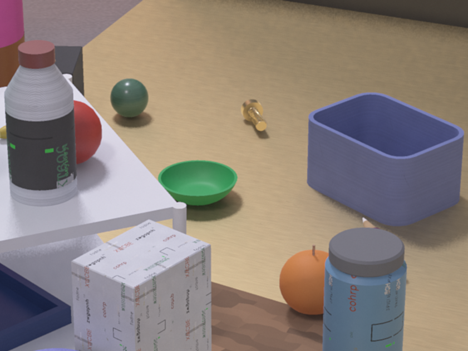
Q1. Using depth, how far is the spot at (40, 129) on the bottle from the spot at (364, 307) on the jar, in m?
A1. about 0.3 m

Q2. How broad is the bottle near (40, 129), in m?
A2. about 0.06 m

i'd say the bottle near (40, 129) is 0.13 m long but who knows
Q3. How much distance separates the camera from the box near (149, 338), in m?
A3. about 1.42 m

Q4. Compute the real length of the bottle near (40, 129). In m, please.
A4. about 0.14 m

